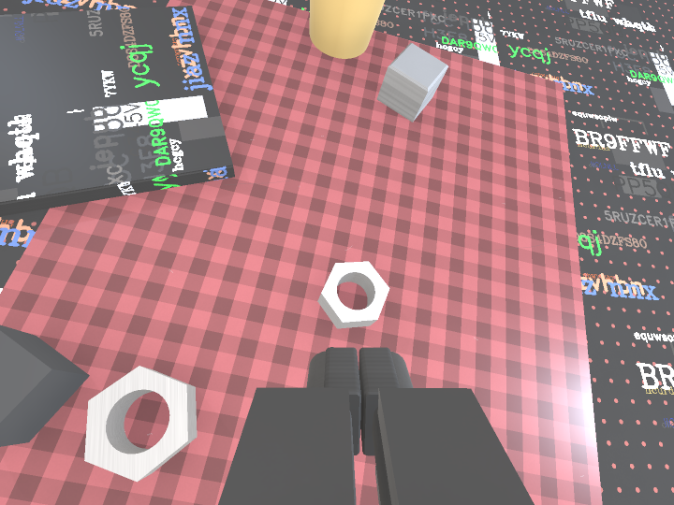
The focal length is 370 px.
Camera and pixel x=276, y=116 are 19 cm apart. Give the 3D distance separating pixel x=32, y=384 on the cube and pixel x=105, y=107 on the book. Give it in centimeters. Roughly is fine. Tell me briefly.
Straight line: 12 cm.
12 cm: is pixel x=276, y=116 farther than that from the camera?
Yes.
